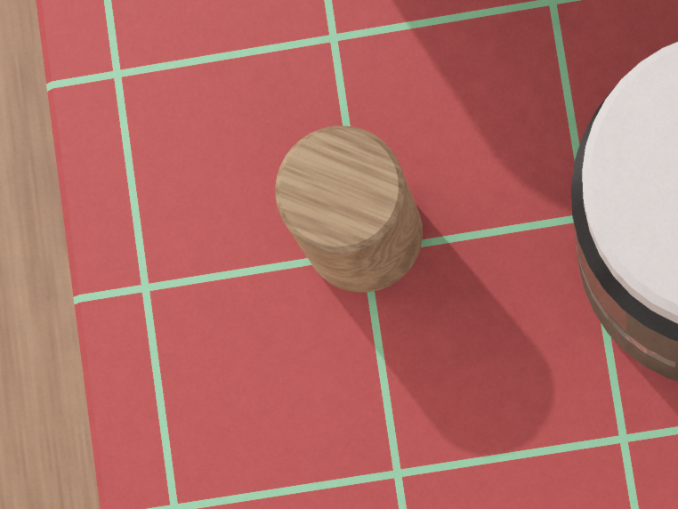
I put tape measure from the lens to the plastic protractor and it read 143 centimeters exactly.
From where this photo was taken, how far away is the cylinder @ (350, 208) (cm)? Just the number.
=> 69
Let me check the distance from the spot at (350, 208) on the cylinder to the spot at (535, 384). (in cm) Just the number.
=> 8
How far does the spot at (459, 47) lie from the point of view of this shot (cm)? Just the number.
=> 75
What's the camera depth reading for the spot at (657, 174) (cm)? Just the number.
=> 65
